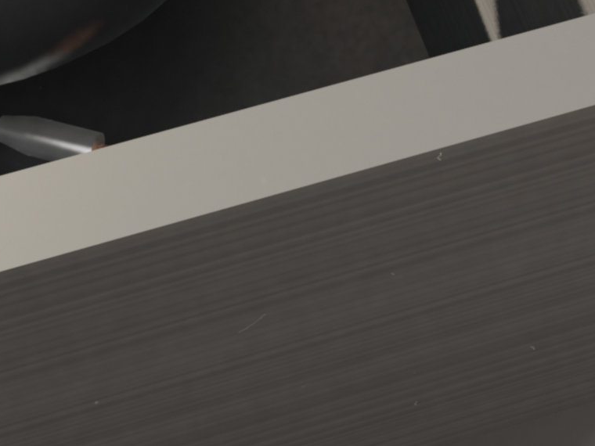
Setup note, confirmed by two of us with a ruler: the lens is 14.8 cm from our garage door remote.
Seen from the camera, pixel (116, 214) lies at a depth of 18.1 cm.
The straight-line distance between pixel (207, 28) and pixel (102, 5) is 7 cm.
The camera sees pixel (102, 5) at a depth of 26.4 cm.
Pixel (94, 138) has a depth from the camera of 31.2 cm.
